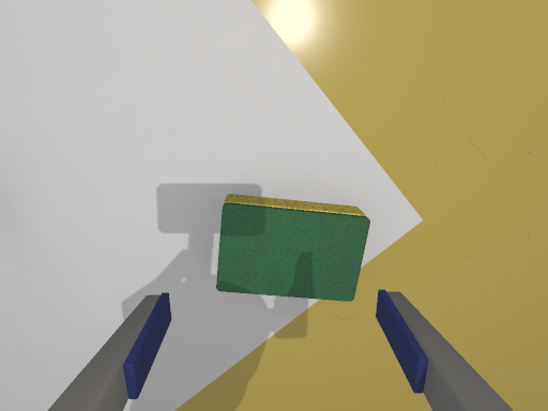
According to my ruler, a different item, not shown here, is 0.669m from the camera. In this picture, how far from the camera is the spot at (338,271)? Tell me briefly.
0.239m, roughly.
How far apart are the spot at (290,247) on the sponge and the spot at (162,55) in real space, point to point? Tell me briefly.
Around 0.153m.
